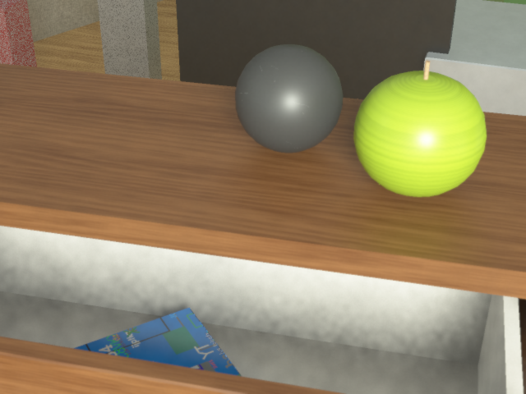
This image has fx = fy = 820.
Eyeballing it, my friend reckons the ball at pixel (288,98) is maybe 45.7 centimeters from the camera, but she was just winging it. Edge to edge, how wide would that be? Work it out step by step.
Depth ≈ 49.6 cm
Endpoints: (235, 98), (342, 98)
Size in pixels = 342 - 235 = 107 px
Real size = depth · size in pixels / focal length = 49.6 · 107 / 820 = 6.5 cm
